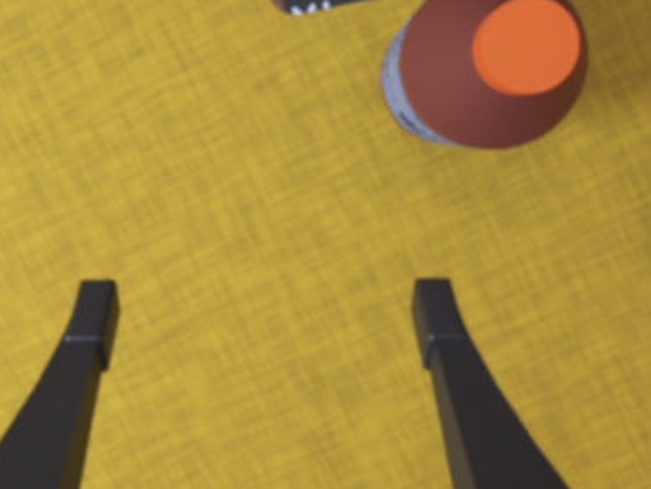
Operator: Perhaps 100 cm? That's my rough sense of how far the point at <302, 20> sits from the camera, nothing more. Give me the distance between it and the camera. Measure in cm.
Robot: 39 cm
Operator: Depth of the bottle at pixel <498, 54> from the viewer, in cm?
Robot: 24 cm
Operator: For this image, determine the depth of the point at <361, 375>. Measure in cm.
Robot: 42 cm
